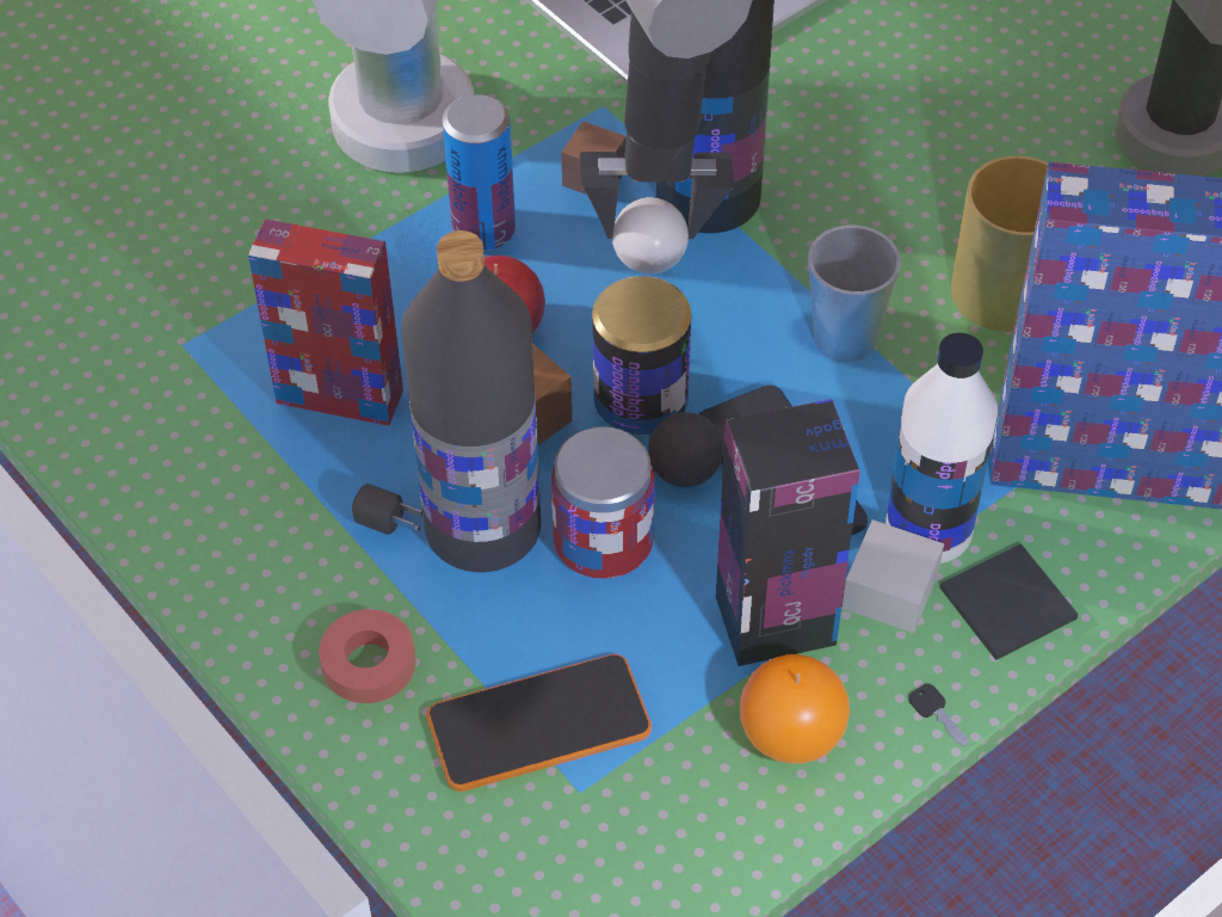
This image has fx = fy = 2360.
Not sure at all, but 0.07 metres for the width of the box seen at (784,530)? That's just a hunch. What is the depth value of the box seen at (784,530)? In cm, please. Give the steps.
Physical size ~ 9.4 cm
Edges: (720, 528), (850, 536)
Apparent size = sqrt((850 - 720)**2 + (536 - 528)**2) = 130 px
Distance = focal length * physical size / apparent size = 2360 * 9.4 / 130 = 170.6 cm
